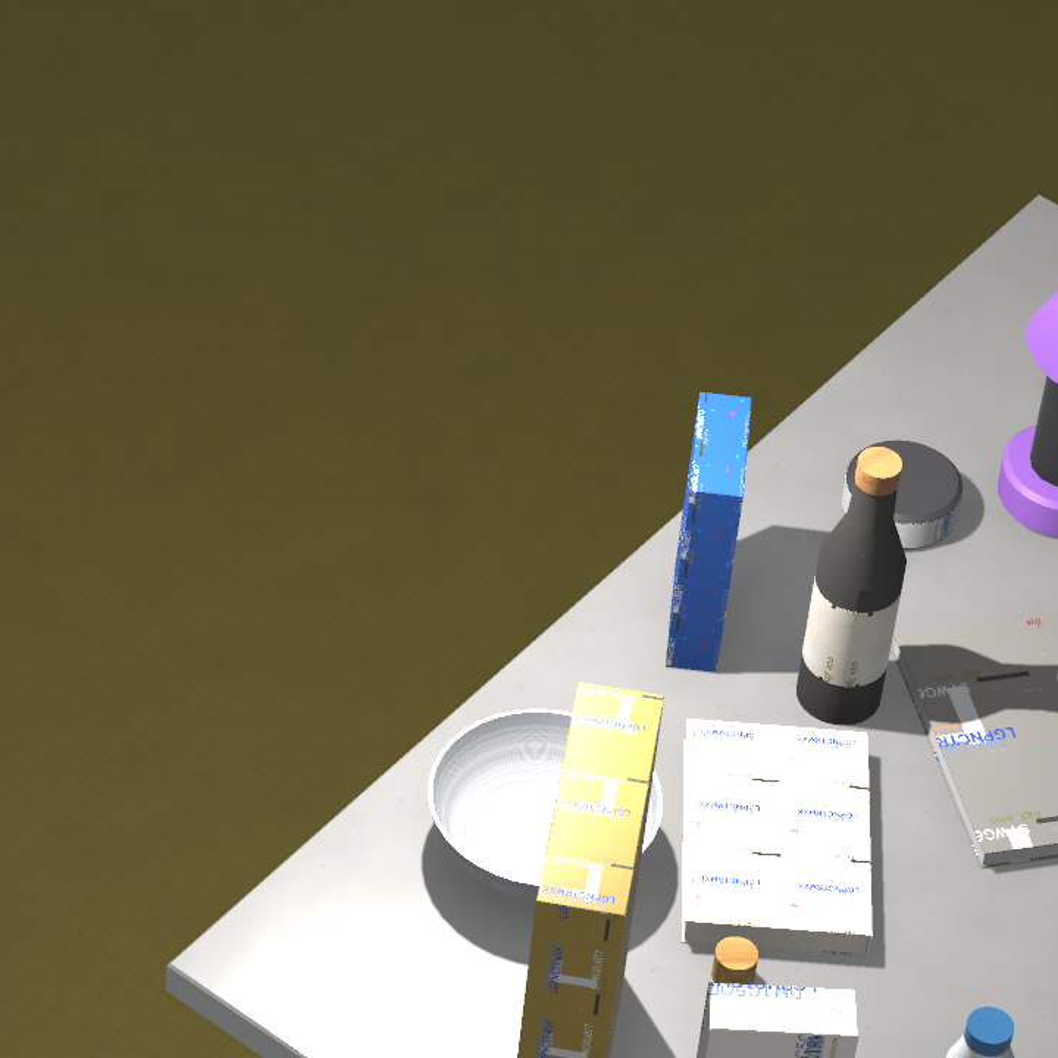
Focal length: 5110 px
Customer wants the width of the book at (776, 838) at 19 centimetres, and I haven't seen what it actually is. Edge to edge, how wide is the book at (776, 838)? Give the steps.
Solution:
Depth ≈ 347.7 cm
Opposite edges: (684, 836), (869, 838)
Size in pixels = √((869 − 684)² + (838 − 836)²) = 185 px
Physical size = depth × size in pixels ÷ focal length = 347.7 × 185 ÷ 5110 = 12.6 cm
